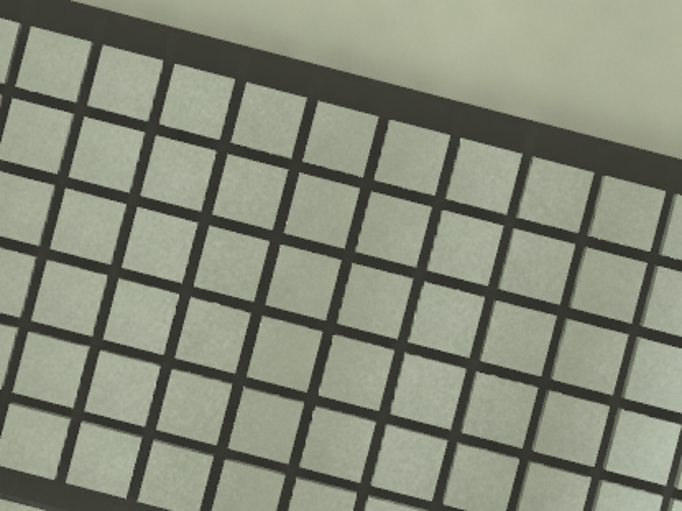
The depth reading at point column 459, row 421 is 0.347 m.
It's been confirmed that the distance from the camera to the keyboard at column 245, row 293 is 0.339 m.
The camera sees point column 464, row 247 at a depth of 0.342 m.
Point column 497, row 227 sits 0.342 m from the camera.
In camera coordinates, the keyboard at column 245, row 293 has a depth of 0.339 m.
